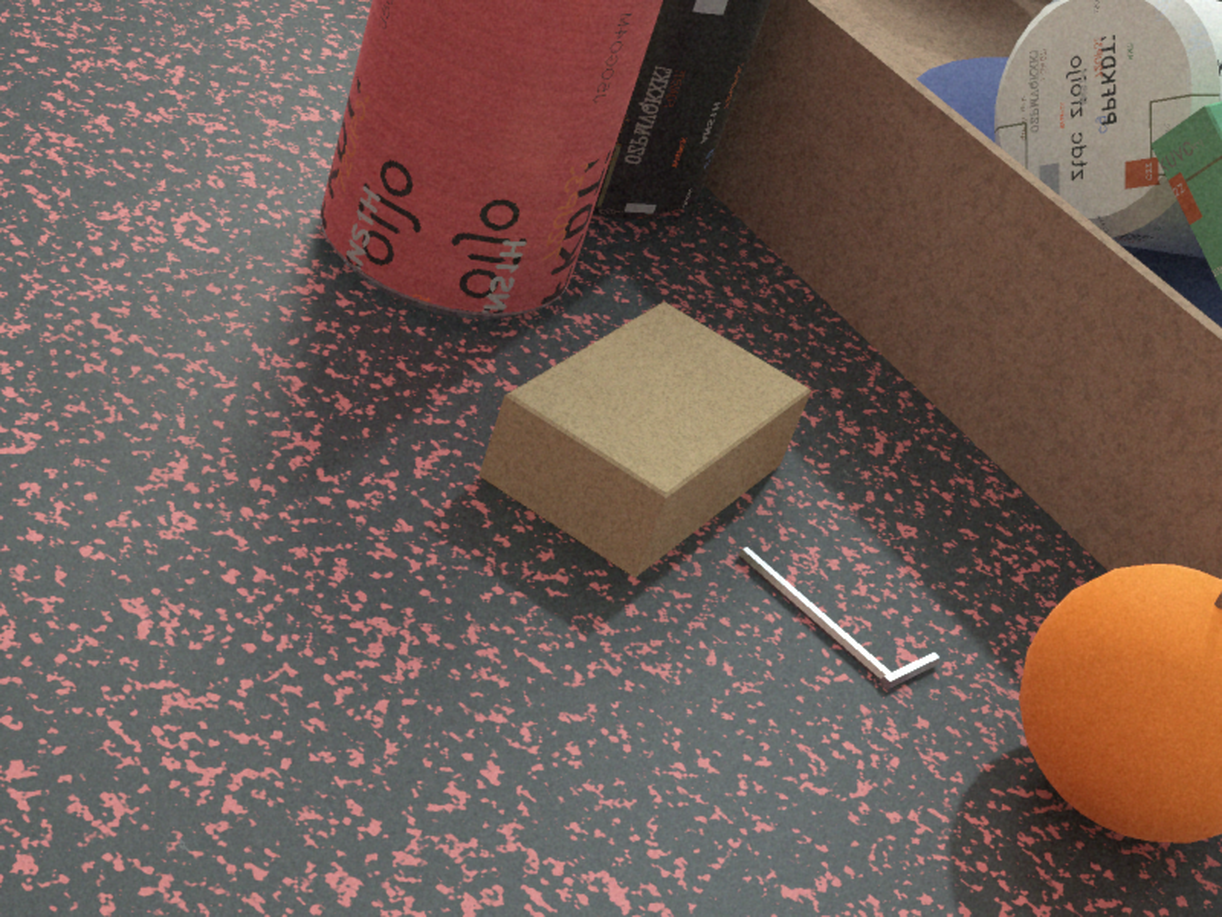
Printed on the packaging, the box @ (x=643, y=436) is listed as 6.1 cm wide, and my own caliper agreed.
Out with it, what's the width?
6.1 cm
